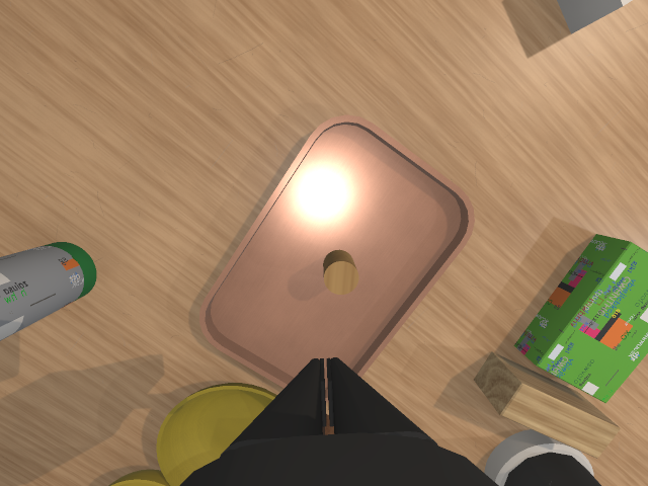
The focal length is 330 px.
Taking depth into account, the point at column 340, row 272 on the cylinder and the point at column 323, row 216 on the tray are 5 centimeters apart.
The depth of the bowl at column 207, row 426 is 29.5 centimeters.
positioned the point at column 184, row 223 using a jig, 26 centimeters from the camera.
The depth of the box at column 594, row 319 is 24.8 centimeters.
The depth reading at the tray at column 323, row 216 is 25.7 centimeters.
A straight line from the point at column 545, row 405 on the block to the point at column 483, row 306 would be 8.1 centimeters long.
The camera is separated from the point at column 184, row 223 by 26 centimeters.
